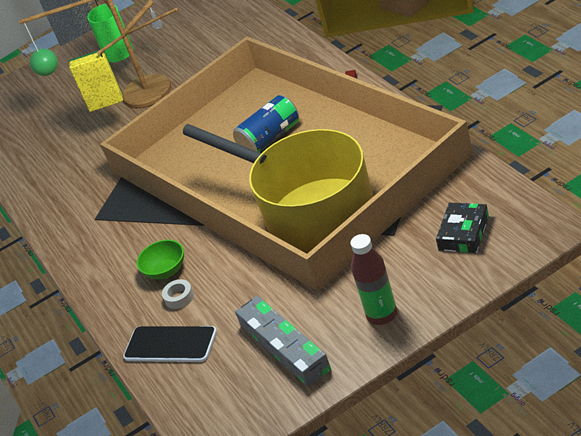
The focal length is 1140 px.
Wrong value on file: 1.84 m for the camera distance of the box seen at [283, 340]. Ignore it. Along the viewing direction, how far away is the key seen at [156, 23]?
2.43 m
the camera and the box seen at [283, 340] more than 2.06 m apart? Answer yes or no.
no
